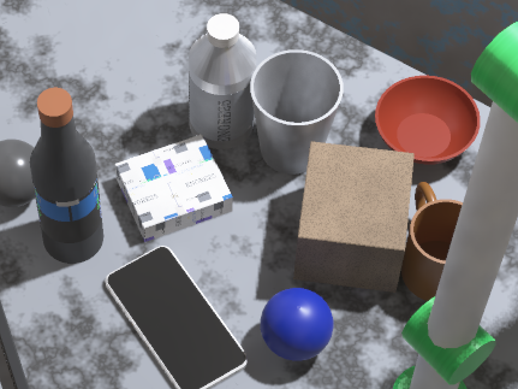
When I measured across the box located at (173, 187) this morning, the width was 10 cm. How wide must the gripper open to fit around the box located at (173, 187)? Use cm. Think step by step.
True span ≈ 10.0 cm, as given
No estimate is needed, so the answer is 10.0 cm.
